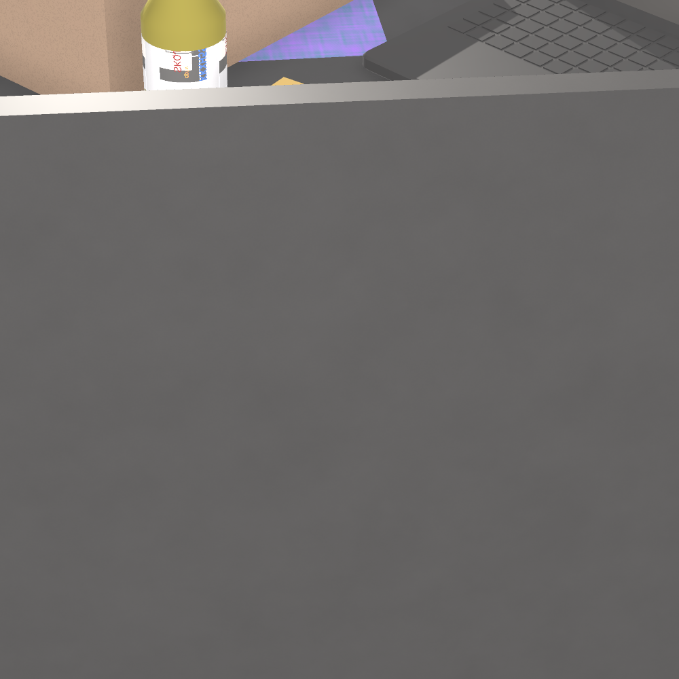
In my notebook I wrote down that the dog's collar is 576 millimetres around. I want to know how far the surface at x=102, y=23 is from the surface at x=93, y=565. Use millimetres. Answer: 387 millimetres
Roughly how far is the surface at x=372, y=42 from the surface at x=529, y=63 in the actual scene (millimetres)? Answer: 131 millimetres
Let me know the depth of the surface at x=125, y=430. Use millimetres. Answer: 1011 millimetres
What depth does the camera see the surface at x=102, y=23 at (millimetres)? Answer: 1217 millimetres
